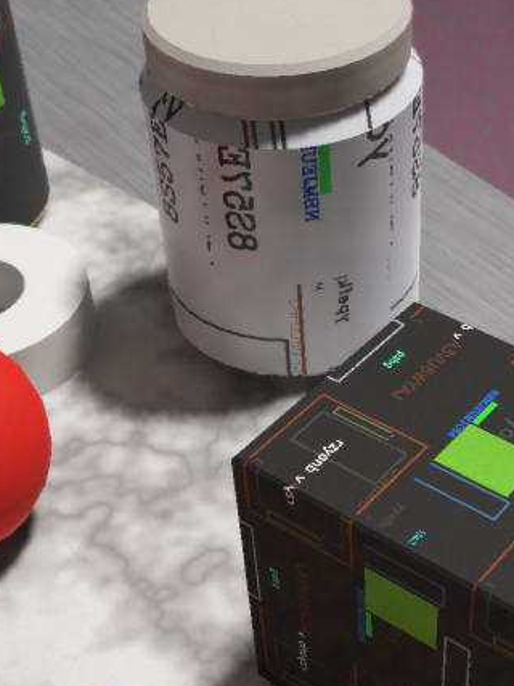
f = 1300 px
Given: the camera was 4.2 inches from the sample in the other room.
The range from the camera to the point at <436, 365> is 10.9 inches.
